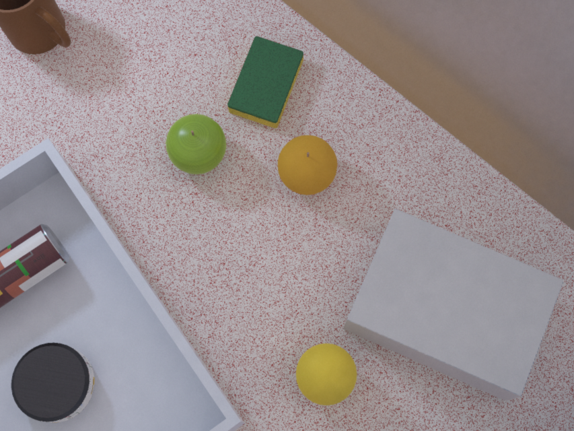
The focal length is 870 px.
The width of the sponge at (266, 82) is 0.07m.
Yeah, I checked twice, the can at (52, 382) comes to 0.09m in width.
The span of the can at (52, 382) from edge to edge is 0.09m.
